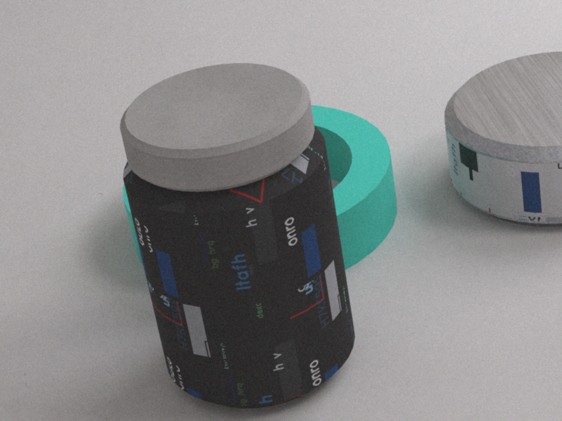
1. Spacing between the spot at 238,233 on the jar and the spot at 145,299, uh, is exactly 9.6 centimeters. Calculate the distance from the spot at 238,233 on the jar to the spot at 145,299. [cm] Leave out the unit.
9.6
